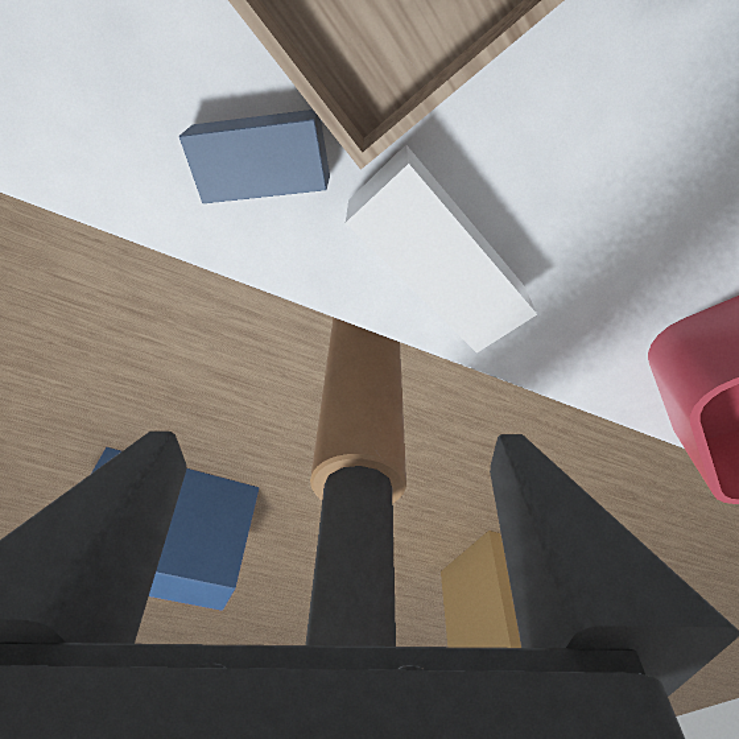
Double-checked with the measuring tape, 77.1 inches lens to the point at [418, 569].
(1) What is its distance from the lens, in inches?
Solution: Using the given value, 77.1 inches.
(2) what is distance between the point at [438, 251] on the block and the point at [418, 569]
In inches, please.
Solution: I get 77.5 inches.
